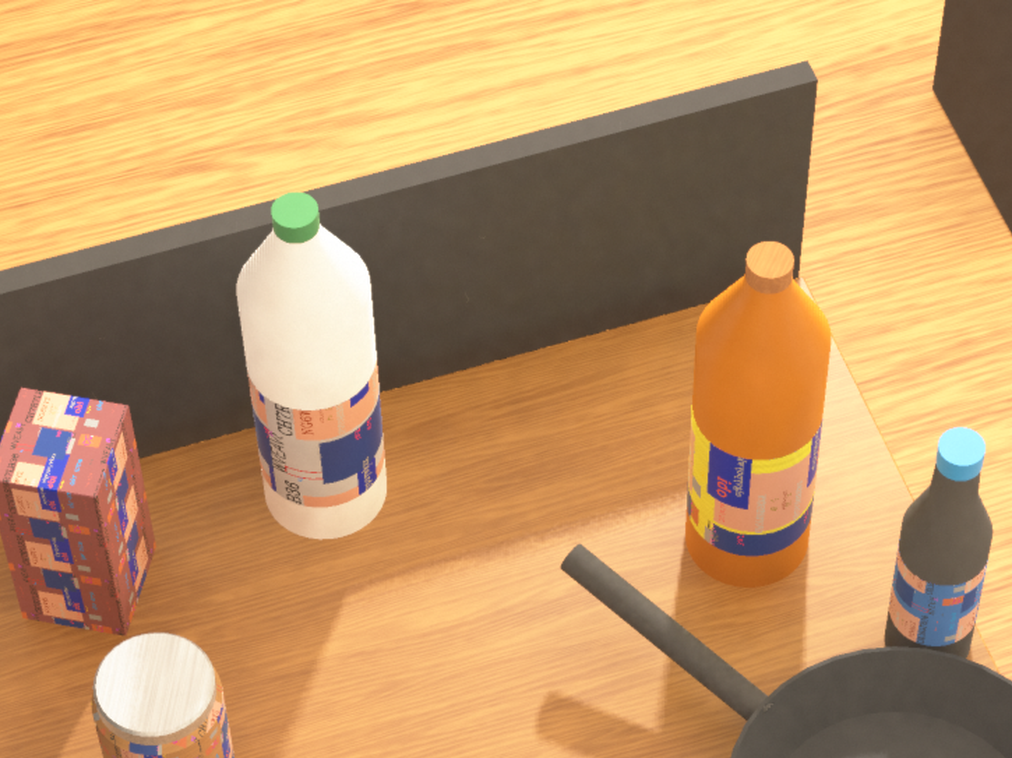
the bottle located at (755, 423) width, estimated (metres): 0.09
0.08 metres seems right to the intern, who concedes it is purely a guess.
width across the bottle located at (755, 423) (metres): 0.09
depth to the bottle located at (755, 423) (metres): 2.04
